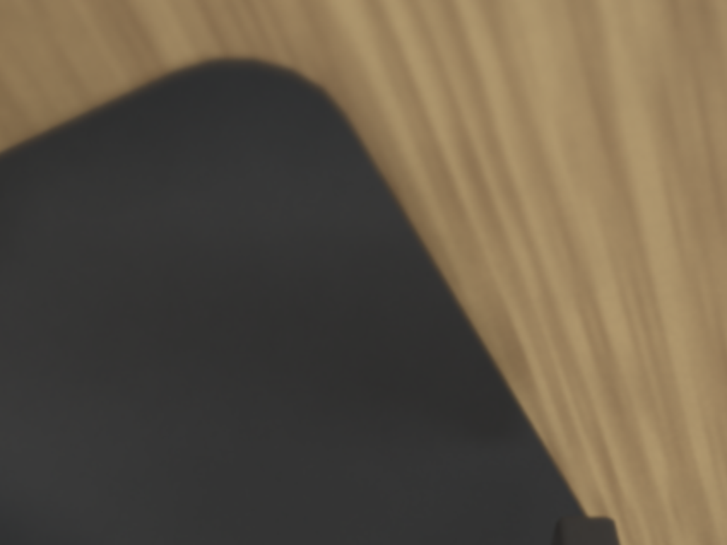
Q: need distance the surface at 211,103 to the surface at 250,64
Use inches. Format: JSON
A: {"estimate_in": 0.2}
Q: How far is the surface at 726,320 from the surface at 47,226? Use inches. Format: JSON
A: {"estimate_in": 2.7}
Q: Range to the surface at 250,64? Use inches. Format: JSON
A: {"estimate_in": 3.7}
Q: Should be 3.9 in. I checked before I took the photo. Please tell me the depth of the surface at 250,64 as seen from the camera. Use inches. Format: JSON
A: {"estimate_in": 3.9}
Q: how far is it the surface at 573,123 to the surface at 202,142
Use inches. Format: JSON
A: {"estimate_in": 1.3}
